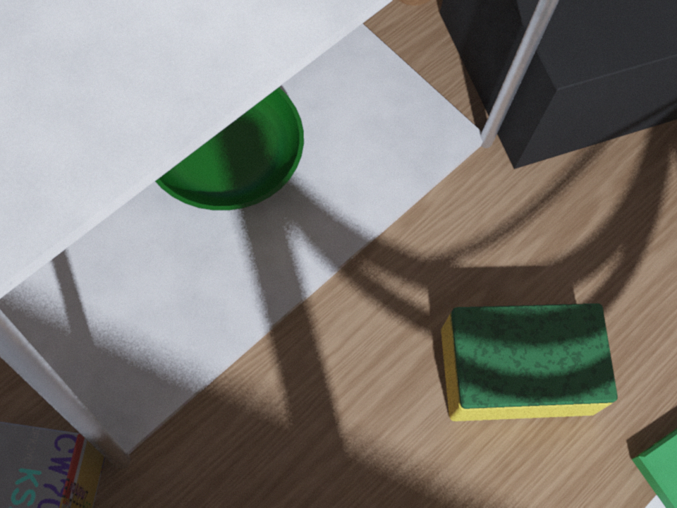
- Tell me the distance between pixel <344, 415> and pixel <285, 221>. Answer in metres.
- 0.13 m.
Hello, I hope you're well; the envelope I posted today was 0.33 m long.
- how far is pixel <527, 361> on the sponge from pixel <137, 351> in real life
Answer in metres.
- 0.22 m.
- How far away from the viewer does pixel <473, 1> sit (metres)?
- 0.57 m.
